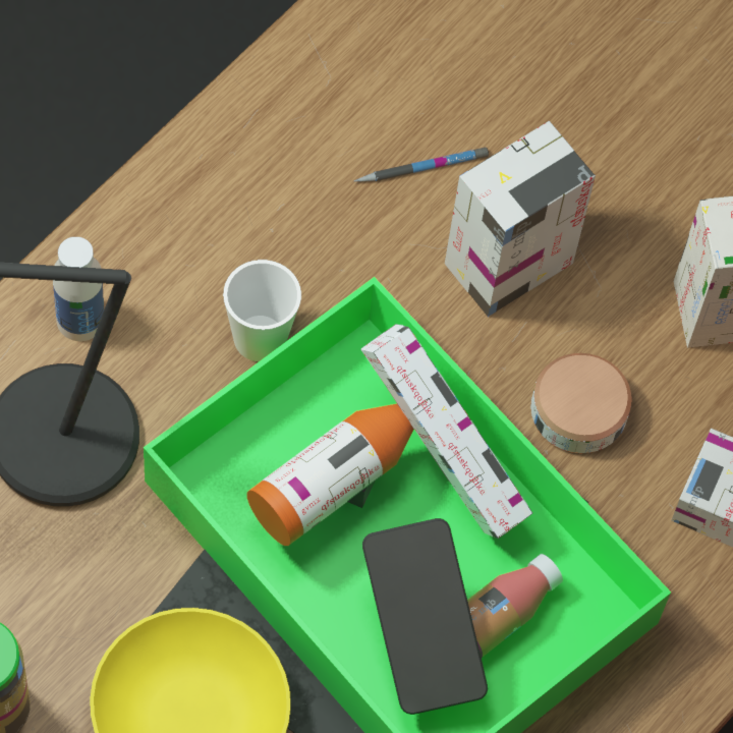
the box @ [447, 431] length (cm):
20
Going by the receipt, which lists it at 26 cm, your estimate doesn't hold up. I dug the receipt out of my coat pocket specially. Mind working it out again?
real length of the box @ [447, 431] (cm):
26
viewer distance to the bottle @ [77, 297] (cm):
338
